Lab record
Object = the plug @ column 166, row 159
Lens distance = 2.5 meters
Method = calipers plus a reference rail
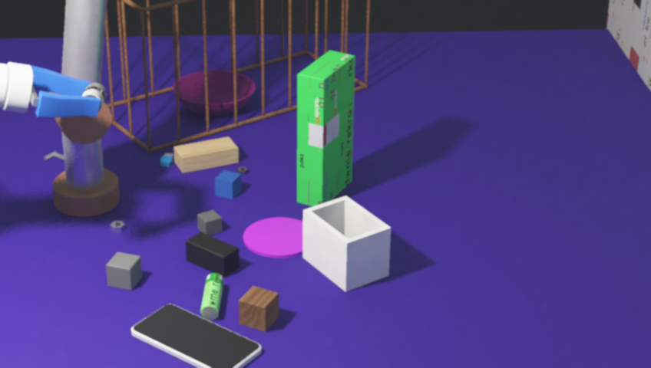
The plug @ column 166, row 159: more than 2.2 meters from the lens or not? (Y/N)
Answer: Y.
